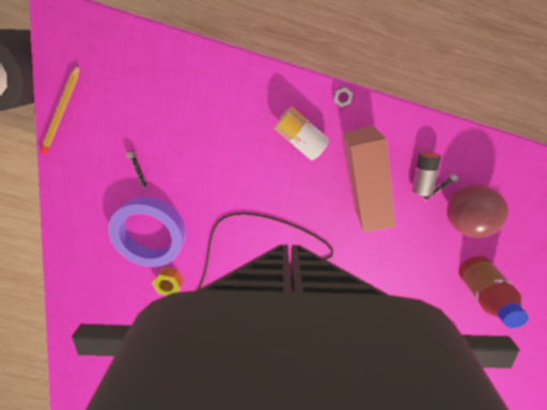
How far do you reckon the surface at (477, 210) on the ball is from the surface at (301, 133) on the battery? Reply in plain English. Just about 22.5 cm.
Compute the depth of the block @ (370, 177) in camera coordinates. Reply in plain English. Roughly 37.1 cm.
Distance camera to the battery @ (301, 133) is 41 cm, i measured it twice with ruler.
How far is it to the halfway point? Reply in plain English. It works out to 20.5 cm.
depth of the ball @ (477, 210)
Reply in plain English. 41.6 cm.
